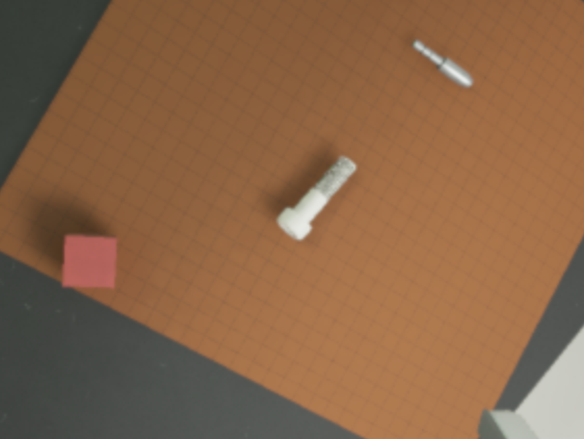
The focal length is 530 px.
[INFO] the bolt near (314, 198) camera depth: 414 mm
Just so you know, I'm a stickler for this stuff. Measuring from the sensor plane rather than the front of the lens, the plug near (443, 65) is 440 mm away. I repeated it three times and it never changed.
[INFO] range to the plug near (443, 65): 440 mm
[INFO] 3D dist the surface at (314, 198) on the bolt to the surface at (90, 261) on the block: 168 mm
